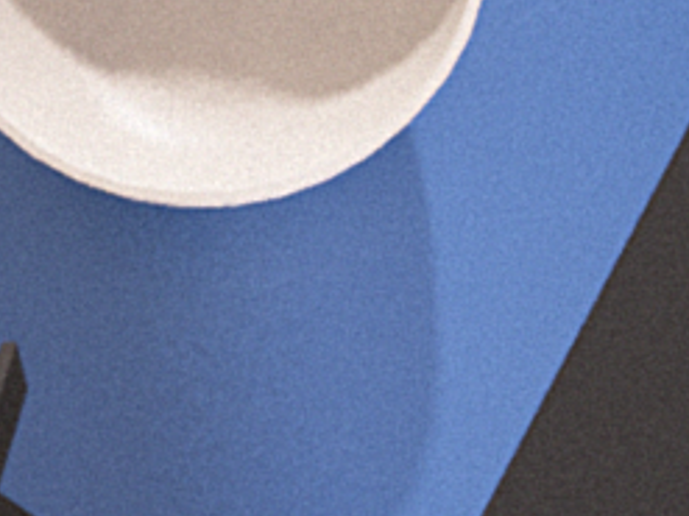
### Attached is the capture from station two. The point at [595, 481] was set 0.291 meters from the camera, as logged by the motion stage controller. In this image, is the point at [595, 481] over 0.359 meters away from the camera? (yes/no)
No.

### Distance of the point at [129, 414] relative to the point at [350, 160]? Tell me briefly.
I get 0.103 meters.

